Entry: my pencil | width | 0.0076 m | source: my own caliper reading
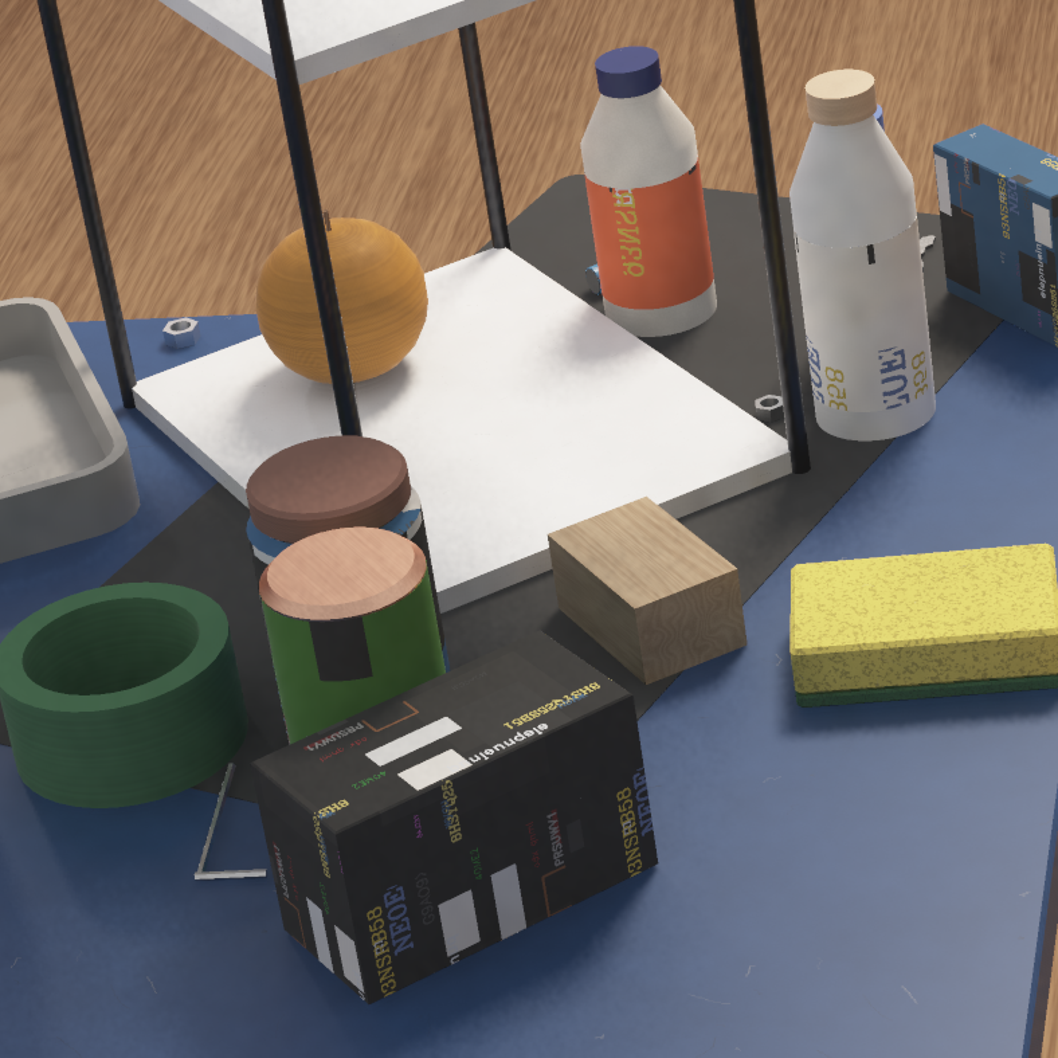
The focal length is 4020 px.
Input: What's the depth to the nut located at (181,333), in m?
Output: 2.02 m
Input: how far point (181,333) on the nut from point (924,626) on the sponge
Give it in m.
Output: 0.51 m
